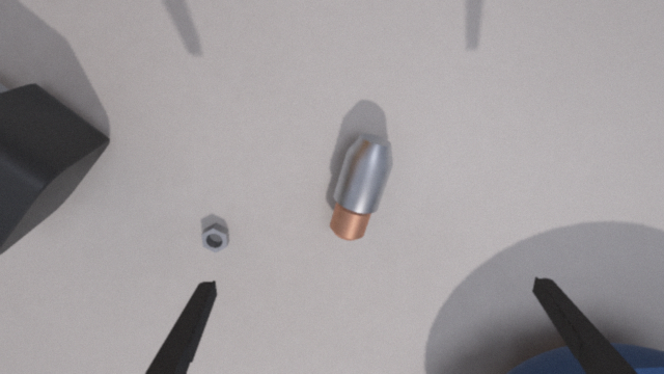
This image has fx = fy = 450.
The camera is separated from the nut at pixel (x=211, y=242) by 7.1 inches.
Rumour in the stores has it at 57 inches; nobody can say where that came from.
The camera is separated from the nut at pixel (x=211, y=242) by 7.1 inches.
